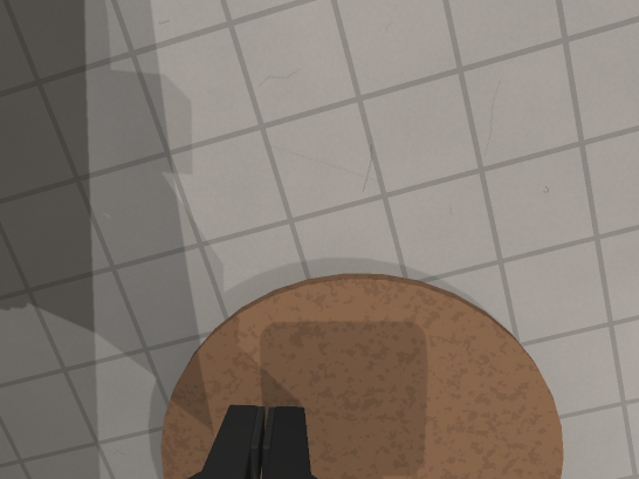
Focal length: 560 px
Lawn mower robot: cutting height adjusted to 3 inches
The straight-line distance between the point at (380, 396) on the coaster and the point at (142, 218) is 3 inches.
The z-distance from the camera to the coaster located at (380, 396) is 5 inches.
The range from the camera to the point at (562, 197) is 5 inches.
